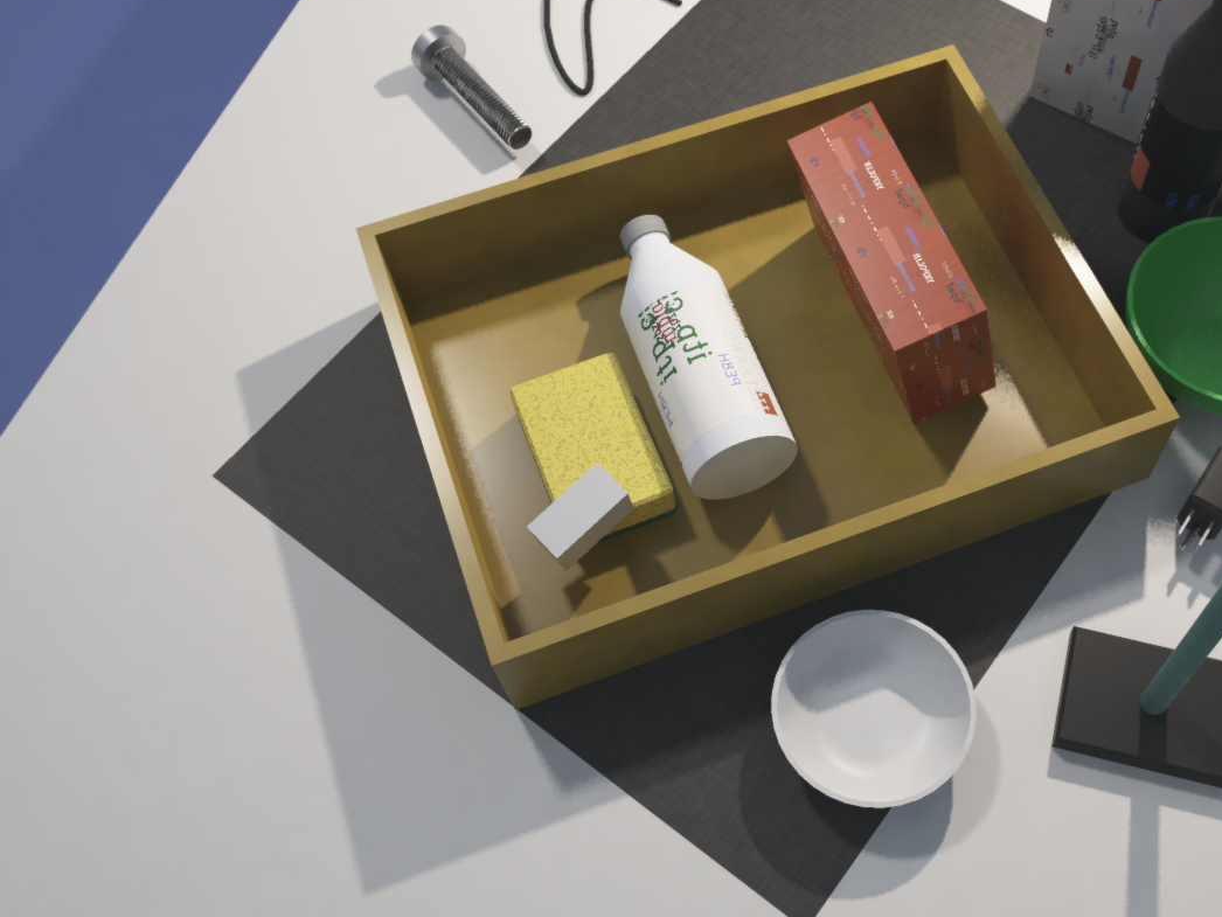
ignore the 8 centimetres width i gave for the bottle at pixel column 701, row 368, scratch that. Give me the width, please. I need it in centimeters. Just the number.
6.4
